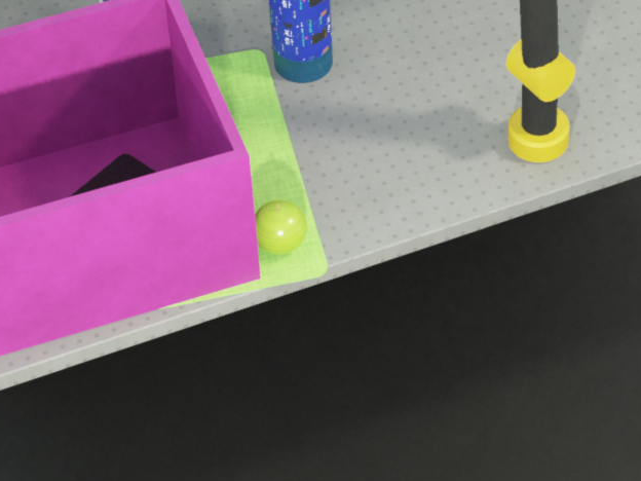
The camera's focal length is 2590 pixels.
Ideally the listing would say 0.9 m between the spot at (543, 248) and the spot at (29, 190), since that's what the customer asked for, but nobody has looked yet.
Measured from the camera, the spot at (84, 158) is 3.2 m away.
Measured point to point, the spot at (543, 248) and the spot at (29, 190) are 1 m apart.
